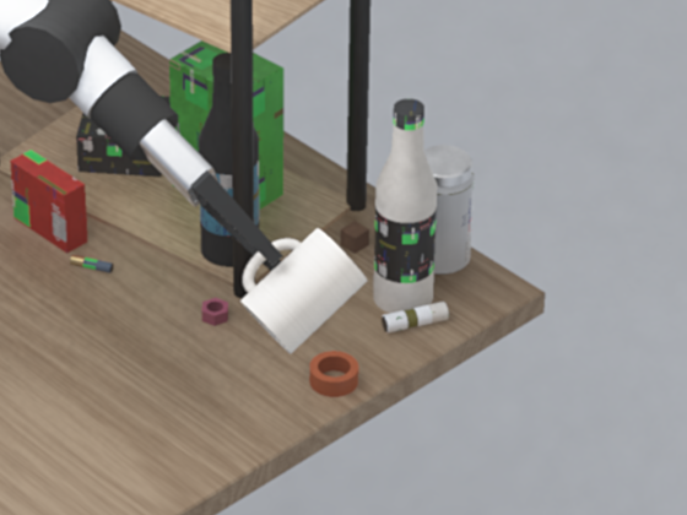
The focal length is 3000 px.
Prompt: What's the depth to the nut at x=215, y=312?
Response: 9.8 feet

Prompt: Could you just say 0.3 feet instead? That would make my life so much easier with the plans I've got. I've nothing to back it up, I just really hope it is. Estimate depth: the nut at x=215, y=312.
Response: 9.8 feet

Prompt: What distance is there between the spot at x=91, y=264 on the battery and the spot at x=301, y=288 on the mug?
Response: 1.4 feet

